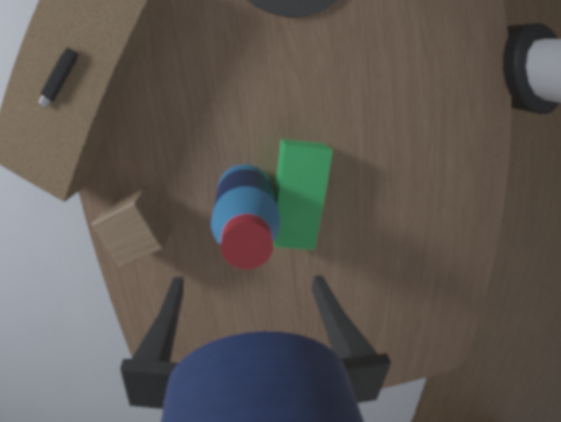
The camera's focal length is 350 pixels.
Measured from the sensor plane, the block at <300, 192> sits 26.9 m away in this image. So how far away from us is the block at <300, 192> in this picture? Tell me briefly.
That 26.9 m doesn't fit this picture. I'd estimate 26.9 centimetres.

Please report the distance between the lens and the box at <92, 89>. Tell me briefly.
It's roughly 20.8 centimetres from the lens.

